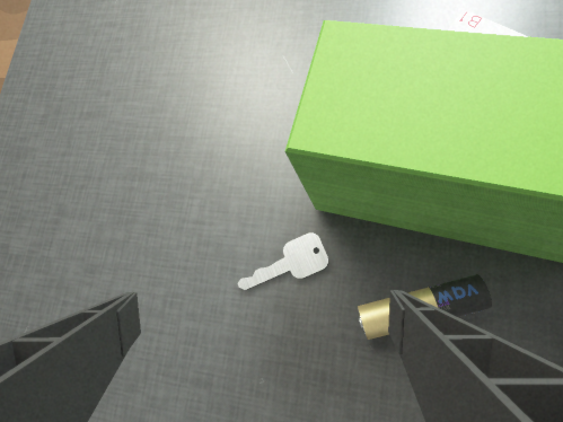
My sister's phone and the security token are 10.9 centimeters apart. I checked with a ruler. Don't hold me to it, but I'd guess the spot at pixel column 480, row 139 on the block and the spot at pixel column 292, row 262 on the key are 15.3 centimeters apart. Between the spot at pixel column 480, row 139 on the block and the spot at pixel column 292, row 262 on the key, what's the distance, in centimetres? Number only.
12.7
